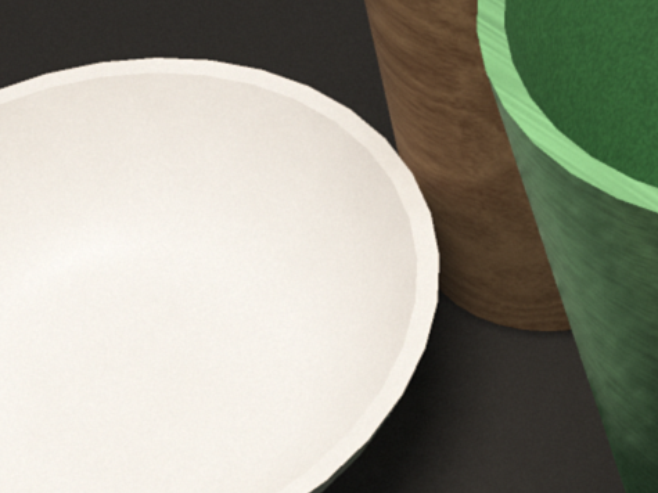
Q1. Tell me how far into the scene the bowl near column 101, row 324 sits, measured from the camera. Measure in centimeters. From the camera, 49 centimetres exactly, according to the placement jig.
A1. 49 centimetres

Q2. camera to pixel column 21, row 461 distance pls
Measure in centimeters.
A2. 47 centimetres

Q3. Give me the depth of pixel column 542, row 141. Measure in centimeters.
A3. 35 centimetres

